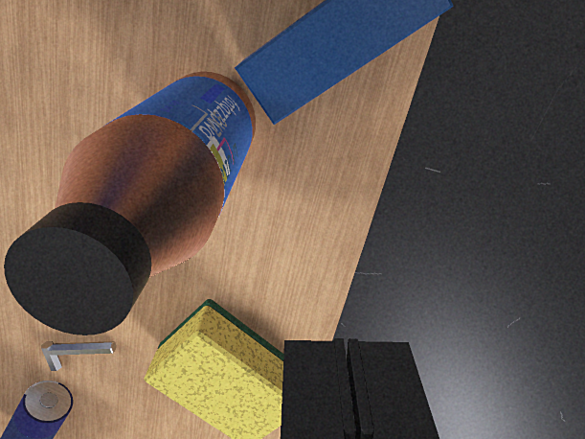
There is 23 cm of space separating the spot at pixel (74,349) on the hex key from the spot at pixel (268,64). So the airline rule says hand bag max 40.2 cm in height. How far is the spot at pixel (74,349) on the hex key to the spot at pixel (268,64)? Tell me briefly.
Based on your figure, 23 cm.
